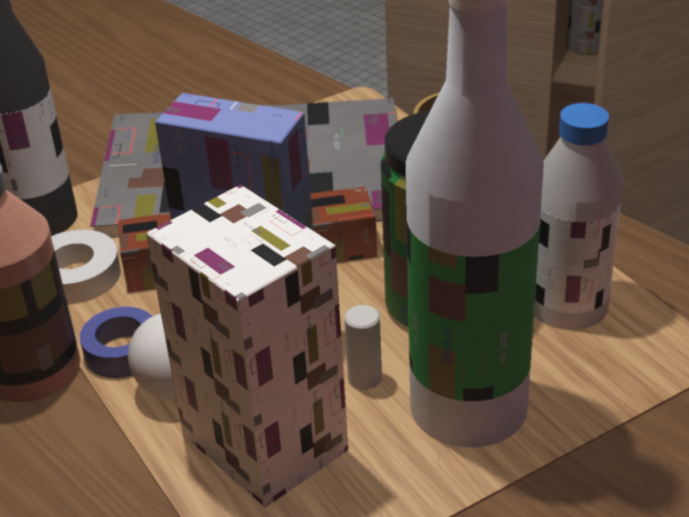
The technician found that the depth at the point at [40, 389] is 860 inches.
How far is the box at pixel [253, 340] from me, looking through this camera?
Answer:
Maybe 25.2 inches.
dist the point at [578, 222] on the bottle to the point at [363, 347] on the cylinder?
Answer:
That's roughly 6.3 inches.
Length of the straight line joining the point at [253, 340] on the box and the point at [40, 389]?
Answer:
Roughly 8.8 inches.
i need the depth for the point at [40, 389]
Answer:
About 31.3 inches, going by the photo. Is 860 inches a typo?
